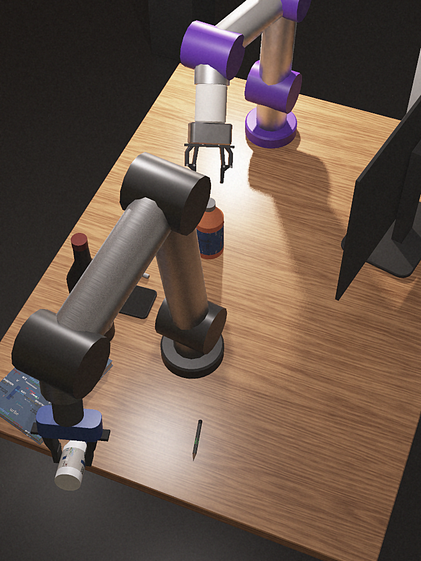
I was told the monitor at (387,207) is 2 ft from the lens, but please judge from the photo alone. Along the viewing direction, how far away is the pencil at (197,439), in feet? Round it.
6 ft
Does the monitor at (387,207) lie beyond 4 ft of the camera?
yes
